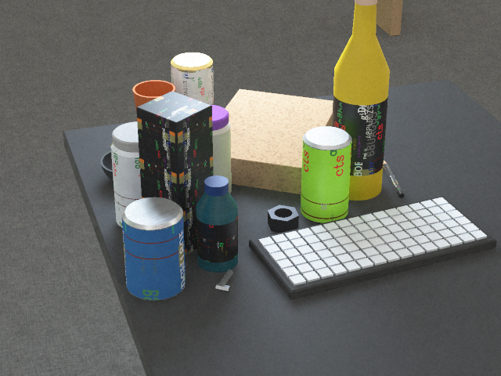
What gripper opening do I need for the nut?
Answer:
around 0.04 metres
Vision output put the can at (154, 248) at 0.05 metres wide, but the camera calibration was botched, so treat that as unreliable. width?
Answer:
around 0.07 metres
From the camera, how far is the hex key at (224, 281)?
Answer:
around 1.33 metres
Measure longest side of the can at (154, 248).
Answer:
around 0.13 metres
